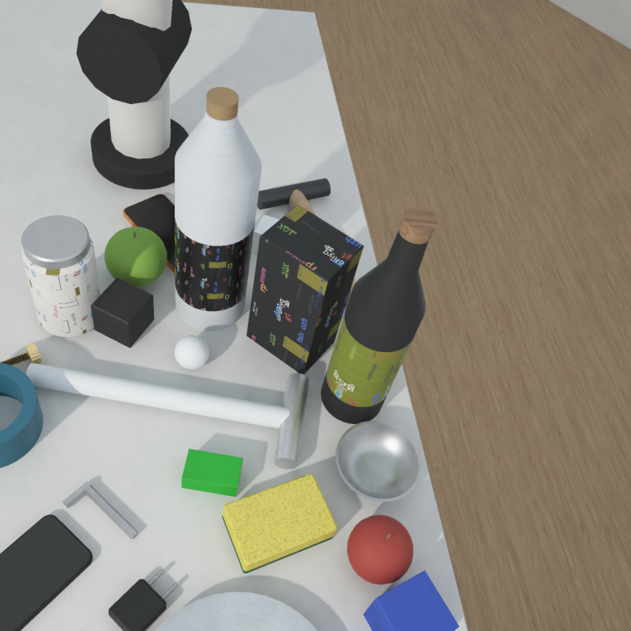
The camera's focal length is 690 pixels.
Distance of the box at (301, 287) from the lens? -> 73.7 centimetres.
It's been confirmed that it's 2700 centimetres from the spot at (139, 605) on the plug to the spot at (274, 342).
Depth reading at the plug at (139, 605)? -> 64.5 centimetres.
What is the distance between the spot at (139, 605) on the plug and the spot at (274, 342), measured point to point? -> I think there's been a mix-up: it looks like 32.5 centimetres, not 2700 centimetres.
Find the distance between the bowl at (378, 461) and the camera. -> 78.6 centimetres.
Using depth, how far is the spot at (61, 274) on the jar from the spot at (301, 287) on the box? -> 25.3 centimetres.
